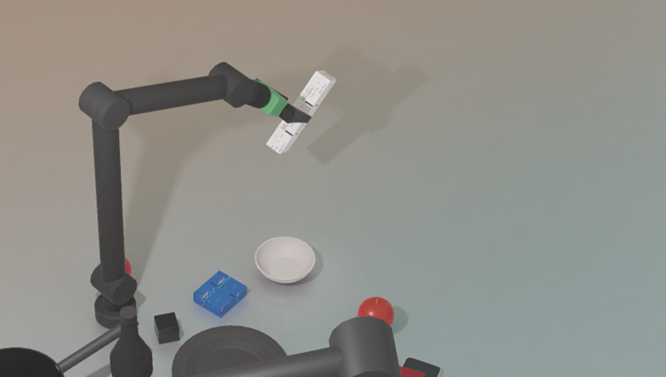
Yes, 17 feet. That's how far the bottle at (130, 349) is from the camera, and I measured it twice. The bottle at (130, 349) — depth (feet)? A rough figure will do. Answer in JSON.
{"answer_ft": 17}
